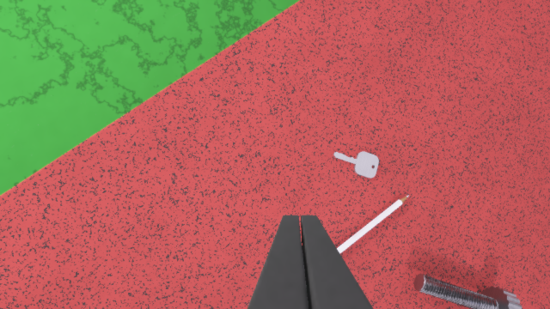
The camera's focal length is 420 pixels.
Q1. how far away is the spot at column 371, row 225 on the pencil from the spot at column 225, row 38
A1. Around 74 centimeters.

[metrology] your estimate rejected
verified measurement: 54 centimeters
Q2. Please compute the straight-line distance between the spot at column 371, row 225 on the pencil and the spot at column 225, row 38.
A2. 54 centimeters.

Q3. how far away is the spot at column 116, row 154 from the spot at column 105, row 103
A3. Around 46 centimeters.

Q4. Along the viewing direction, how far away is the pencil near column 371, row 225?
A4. Around 35 centimeters.

